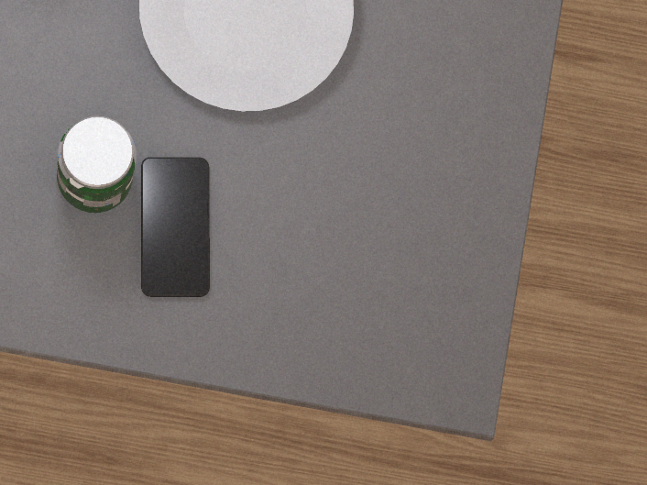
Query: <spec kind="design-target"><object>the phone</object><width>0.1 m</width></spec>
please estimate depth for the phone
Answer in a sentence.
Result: The phone sits about 3.88 m away.
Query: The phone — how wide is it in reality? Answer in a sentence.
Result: It's about 0.08 m across.
